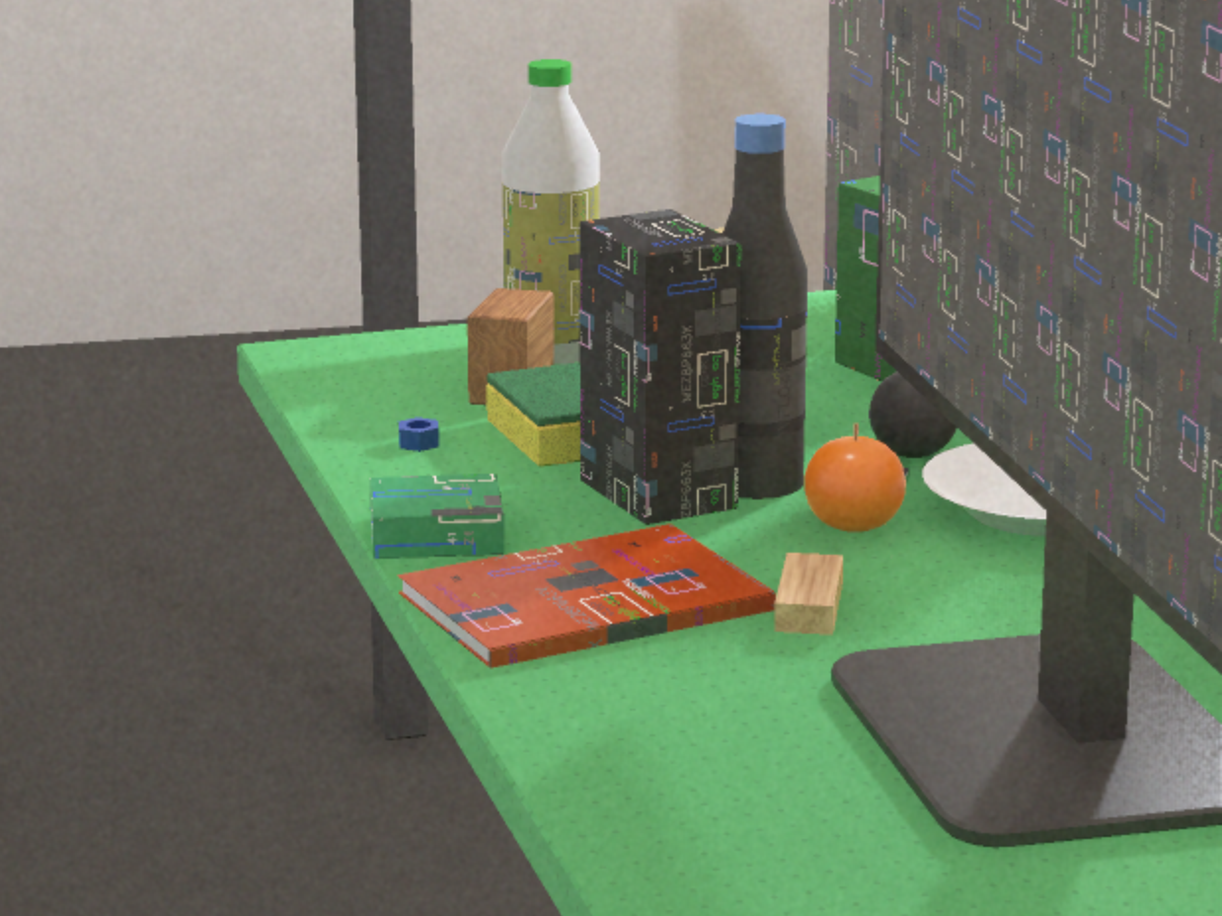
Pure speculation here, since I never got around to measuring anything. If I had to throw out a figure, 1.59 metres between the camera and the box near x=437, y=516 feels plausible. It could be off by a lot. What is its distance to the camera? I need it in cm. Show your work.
Actual size ≈ 7.6 cm
Endpoints: (373, 518), (503, 513)
Size in pixels = √((503 − 373)² + (518 − 513)²) = 130 px
Focal length ≈ 3050 px
Distance = focal length × actual size / size in pixels = 3050 × 7.6 / 130 = 178.3 cm
